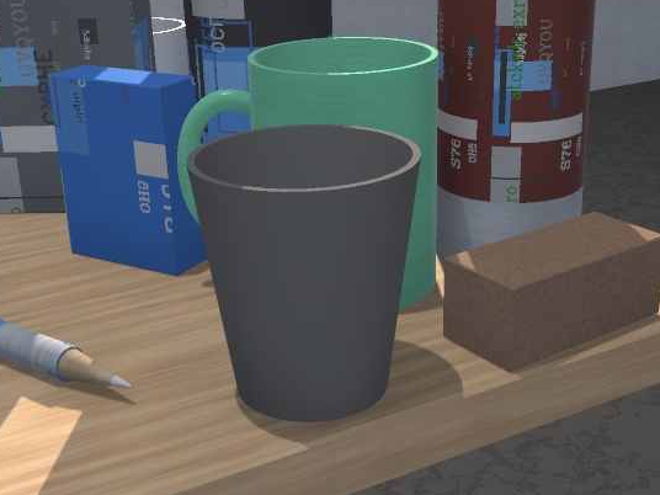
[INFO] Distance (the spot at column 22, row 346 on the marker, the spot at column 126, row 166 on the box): 4.9 in.
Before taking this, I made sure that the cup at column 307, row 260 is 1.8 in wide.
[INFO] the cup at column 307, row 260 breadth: 1.8 in.
